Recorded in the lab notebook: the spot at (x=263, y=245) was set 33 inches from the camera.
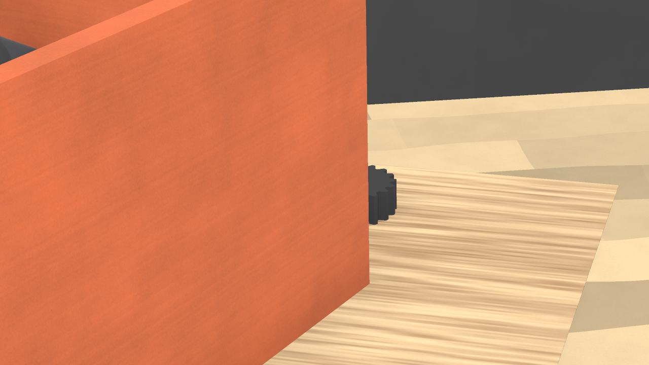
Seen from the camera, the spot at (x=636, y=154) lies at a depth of 43.6 inches.
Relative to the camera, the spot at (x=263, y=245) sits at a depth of 33 inches.
